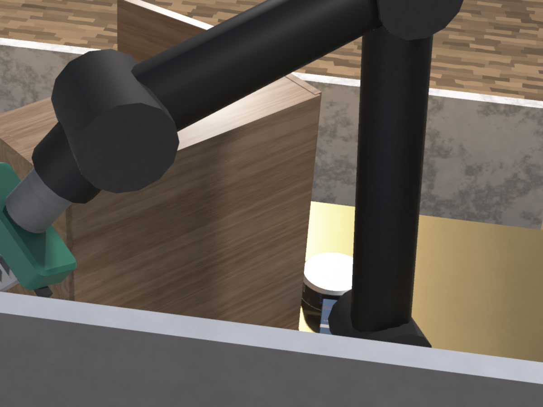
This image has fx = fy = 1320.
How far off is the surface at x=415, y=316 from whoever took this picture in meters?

1.618 meters

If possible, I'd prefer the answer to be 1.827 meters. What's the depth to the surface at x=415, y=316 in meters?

1.618 meters

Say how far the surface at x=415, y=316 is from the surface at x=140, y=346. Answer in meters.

0.846 meters

